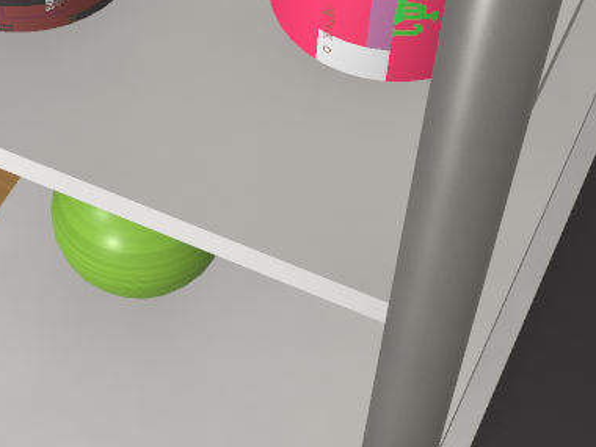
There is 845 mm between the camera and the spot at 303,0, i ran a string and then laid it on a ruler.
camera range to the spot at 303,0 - 845 mm
